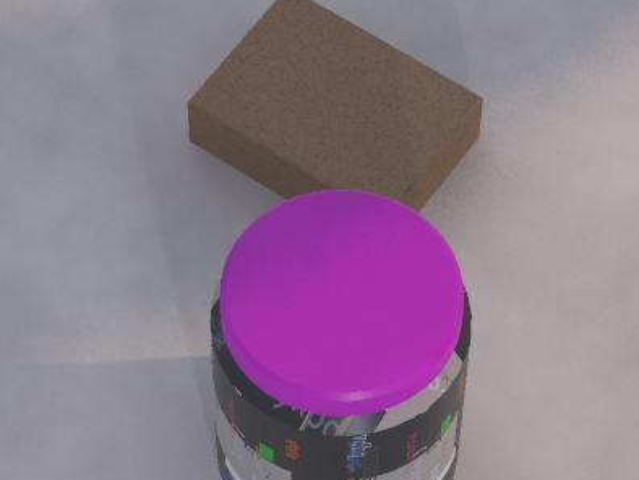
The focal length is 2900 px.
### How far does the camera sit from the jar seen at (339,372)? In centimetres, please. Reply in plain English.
The jar seen at (339,372) is at a depth of 95.7 centimeters.

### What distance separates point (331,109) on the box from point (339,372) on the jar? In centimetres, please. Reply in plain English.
Measured point to point, point (331,109) on the box and point (339,372) on the jar are 18.9 centimeters apart.

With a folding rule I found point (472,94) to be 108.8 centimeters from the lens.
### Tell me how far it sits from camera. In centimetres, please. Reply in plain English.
The z-distance from the camera to point (472,94) is 108.8 centimeters.

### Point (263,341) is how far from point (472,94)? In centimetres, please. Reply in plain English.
Straight-line distance, point (472,94) to point (263,341): 19.5 centimeters.

